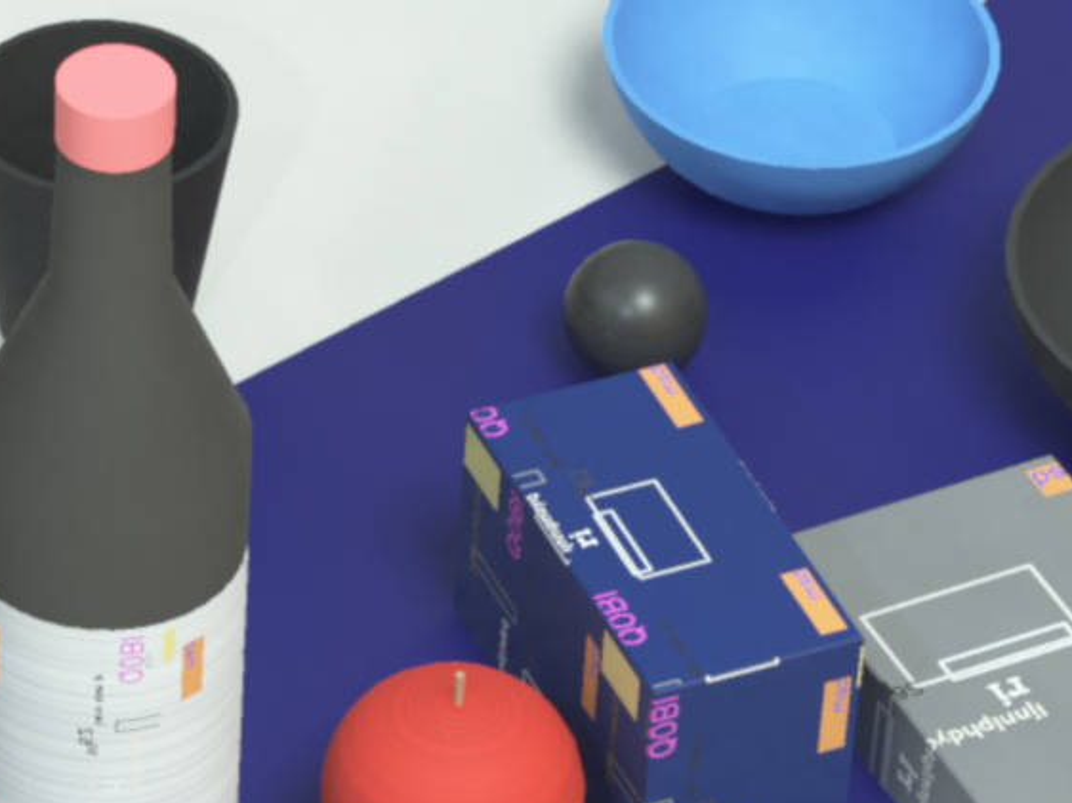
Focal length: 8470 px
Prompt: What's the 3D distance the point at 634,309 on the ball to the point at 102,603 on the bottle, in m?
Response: roughly 0.34 metres

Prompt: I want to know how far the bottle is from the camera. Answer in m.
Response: 2.19 metres from the camera.

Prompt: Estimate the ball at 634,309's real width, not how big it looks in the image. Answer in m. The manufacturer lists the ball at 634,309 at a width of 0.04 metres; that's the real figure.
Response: That's given as 0.04 metres.

